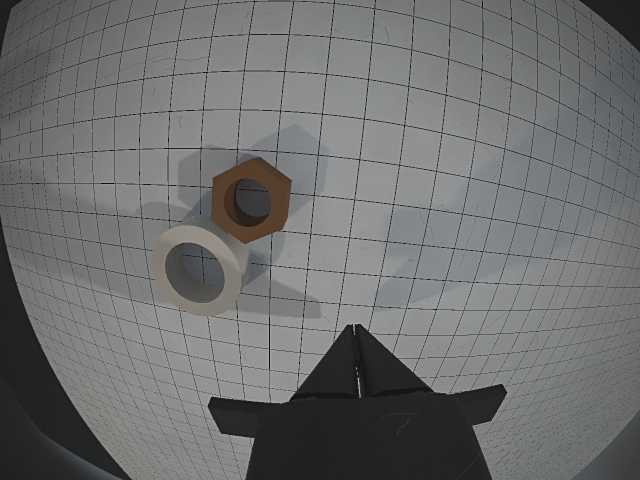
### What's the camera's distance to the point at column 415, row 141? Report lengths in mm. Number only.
121

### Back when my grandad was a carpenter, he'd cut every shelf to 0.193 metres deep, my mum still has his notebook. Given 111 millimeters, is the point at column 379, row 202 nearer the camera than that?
nope

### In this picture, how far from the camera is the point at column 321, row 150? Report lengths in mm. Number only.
123

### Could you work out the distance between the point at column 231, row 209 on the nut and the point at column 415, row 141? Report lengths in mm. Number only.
90

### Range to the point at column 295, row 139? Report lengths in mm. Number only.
122

